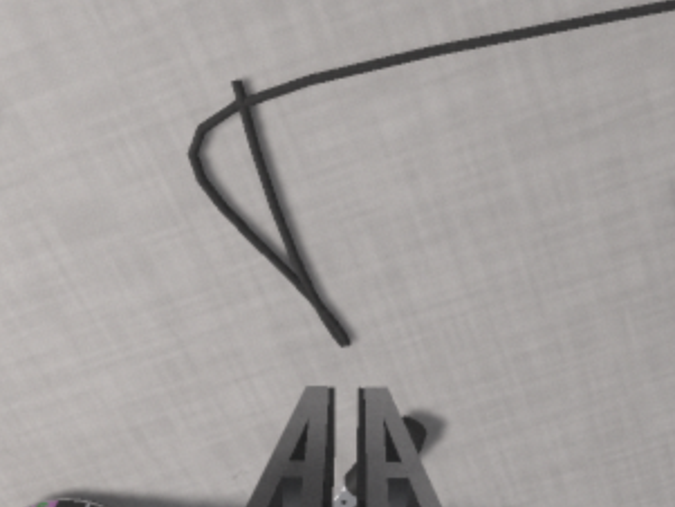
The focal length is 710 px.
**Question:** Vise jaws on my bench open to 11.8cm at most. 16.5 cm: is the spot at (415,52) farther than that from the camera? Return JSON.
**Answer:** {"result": true}

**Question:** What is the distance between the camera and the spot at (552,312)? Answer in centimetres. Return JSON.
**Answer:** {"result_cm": 24}

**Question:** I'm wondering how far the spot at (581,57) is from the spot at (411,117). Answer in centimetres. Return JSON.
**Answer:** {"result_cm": 5.2}

